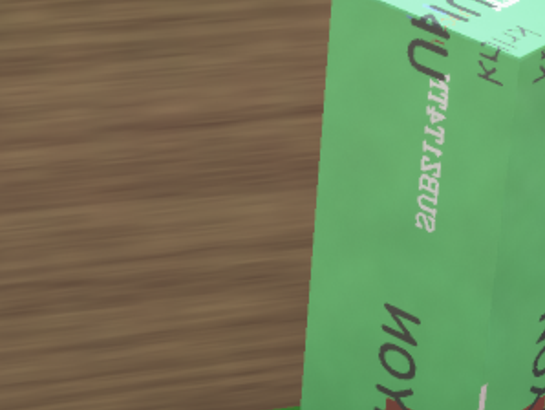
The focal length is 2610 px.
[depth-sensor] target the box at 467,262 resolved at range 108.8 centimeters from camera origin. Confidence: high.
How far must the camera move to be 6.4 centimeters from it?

102.4 centimeters

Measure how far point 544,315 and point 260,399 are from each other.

approx. 62.7 centimeters

